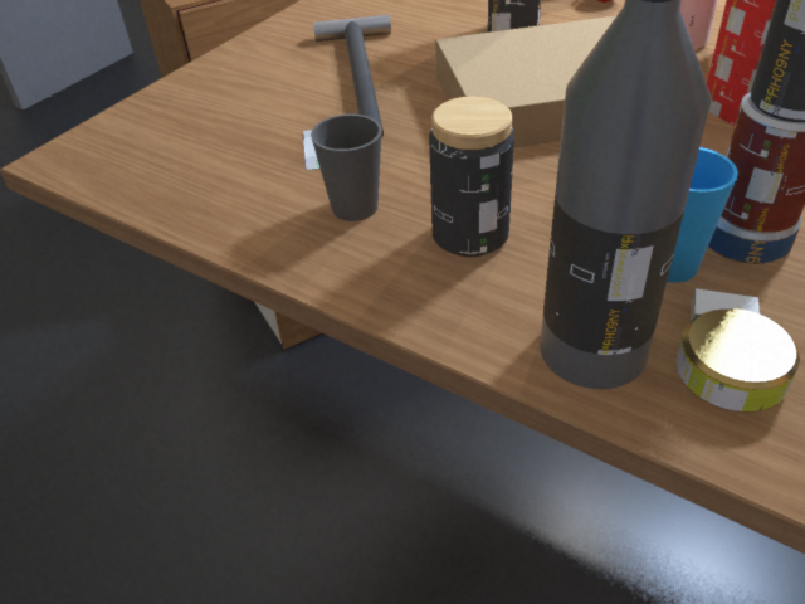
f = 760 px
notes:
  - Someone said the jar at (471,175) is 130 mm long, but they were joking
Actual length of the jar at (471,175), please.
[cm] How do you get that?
Distance ~ 69.9 cm
Opposite edges: (471, 97), (471, 256)
Span in the image = 256 - 97 = 159 px
Physical span = distance * span in the image / focal length = 69.9 * 159 / 760 = 14.6 cm
